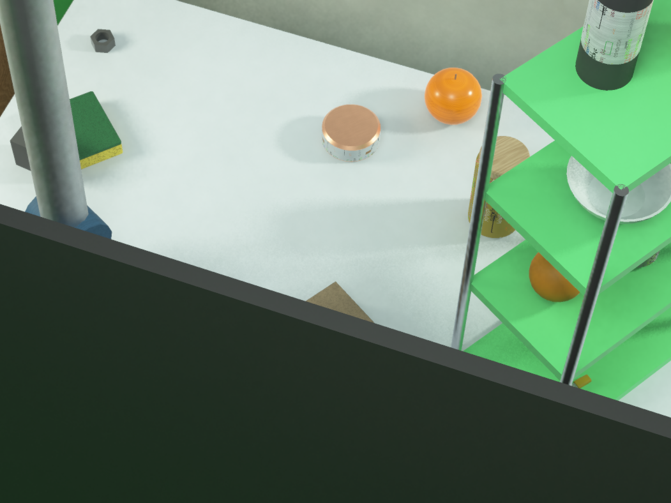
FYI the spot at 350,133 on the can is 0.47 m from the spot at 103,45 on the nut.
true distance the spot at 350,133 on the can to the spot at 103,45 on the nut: 0.47 m
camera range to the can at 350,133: 2.53 m
